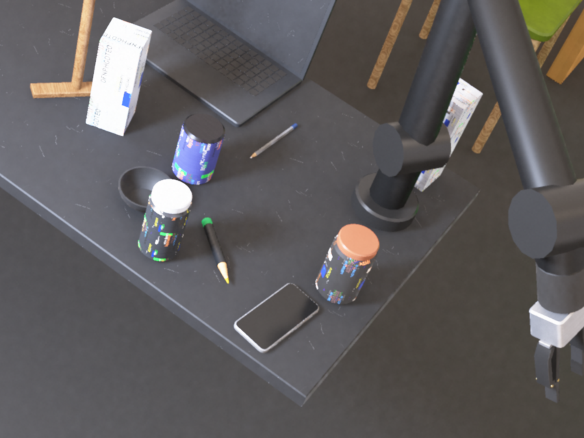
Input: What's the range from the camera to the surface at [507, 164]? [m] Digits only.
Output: 3.14
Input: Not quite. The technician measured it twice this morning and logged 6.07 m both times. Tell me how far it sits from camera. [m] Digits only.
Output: 6.07
